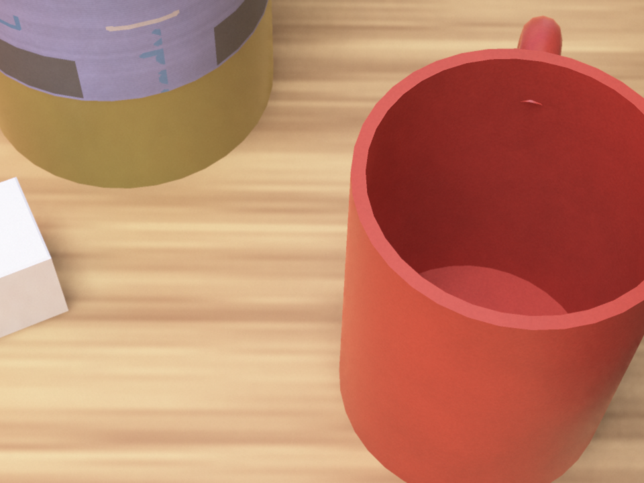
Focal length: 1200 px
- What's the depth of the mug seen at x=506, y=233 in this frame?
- 318 mm.
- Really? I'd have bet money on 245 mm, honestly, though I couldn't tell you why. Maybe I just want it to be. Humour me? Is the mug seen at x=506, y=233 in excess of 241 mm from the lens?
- Yes.
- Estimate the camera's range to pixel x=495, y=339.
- 230 mm.
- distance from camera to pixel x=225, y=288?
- 333 mm.
